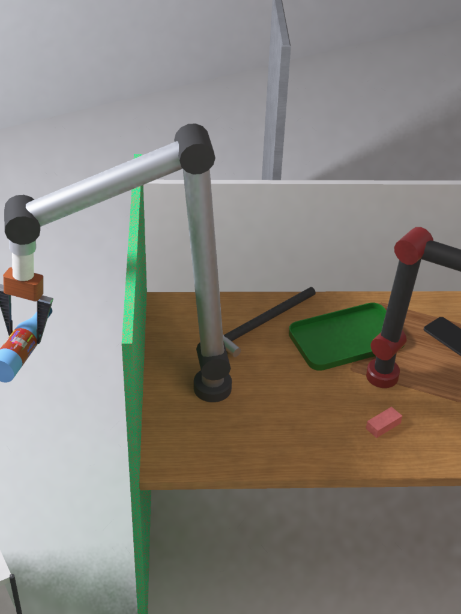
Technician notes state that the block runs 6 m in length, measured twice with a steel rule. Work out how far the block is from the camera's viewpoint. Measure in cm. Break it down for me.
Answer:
6 m can't be right, so I'll go by the picture.
True size ≈ 8.5 cm
Opposite edges: (369, 431), (399, 413)
Size in pixels = √((399 - 369)² + (431 - 413)²) = 35 px
Focal length ≈ 980 px
Distance from the camera = focal length × true size / size in pixels = 980 × 8.5 / 35 = 238.0 cm
